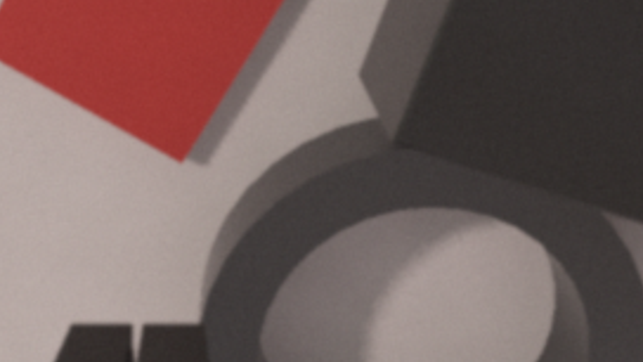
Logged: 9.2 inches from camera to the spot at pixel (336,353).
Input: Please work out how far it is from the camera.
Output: Depth: 9.2 inches.
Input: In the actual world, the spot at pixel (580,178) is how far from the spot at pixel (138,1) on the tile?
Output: Straight line: 3.8 inches.
